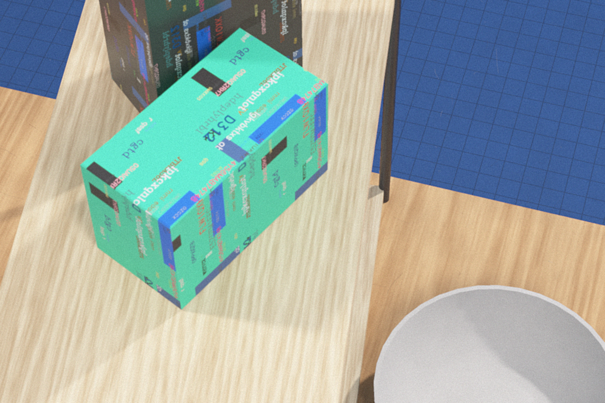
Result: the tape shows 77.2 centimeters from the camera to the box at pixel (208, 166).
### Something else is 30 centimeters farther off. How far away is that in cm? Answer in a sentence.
That would be 107.2 centimeters.

